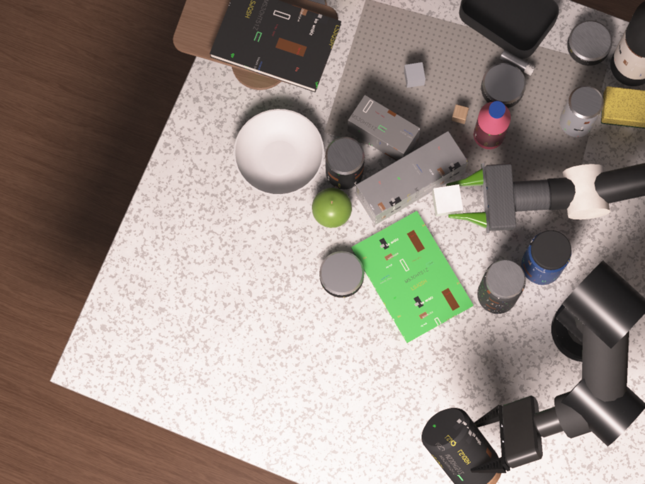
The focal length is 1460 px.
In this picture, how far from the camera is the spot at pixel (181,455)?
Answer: That's 3.41 meters.
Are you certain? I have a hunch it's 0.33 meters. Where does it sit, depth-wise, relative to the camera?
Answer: It's roughly 3.41 meters from the lens.
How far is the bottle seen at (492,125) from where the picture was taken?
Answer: 2.73 meters, roughly.
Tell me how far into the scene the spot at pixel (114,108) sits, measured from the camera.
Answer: Somewhere near 3.61 meters.
